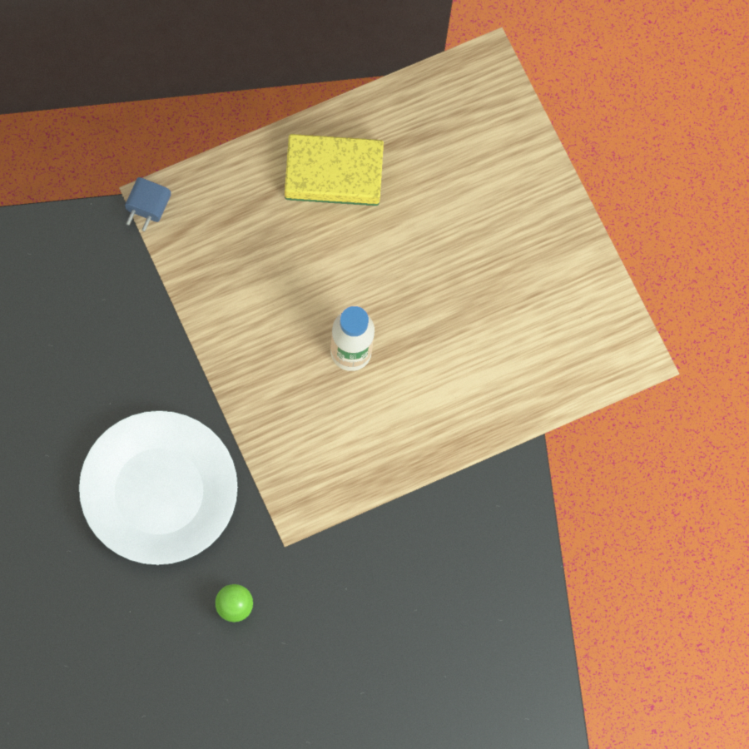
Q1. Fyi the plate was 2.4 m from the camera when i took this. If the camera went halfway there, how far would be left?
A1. 1.2 m.

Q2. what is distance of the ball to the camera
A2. 2.34 m.

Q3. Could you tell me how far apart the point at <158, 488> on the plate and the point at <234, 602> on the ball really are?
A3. 0.13 m.

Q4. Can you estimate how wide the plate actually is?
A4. 0.13 m.

